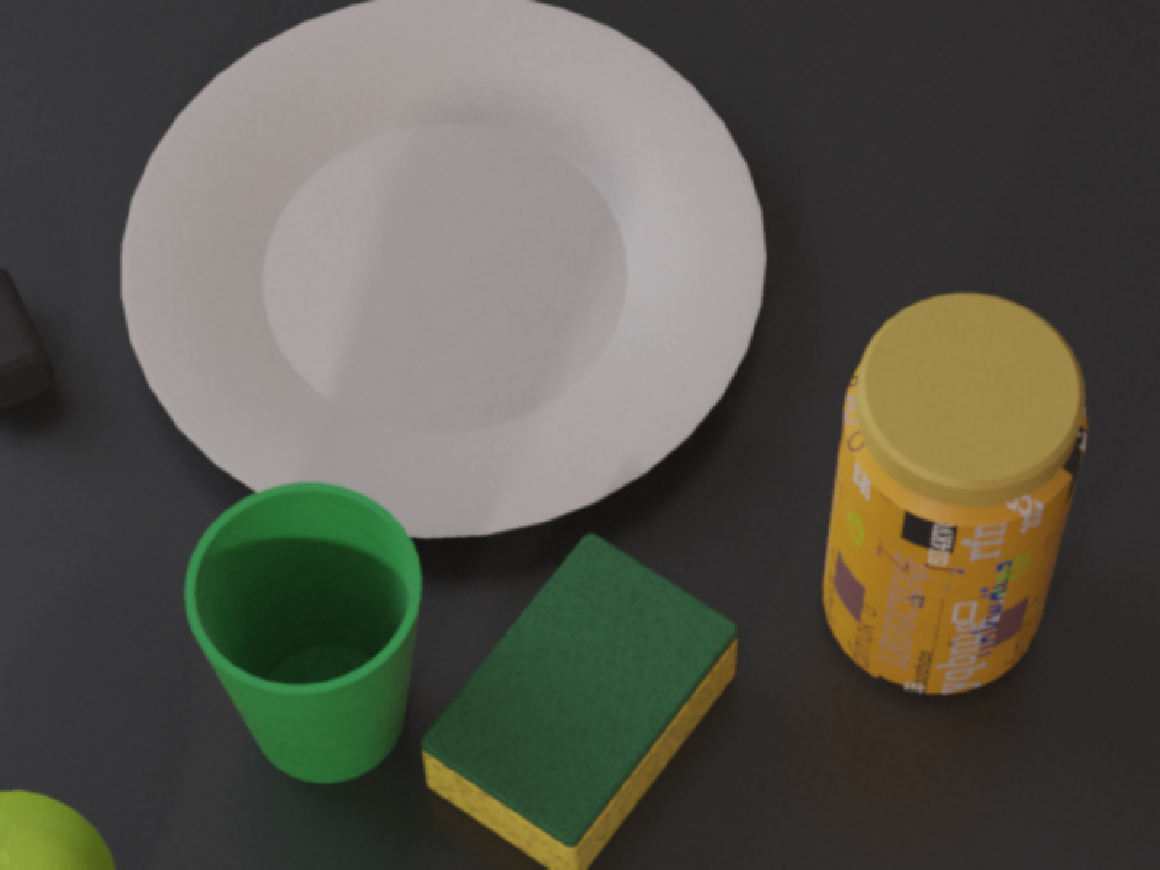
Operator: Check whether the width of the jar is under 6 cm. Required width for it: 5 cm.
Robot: No
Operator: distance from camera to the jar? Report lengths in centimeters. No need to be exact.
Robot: 94 cm
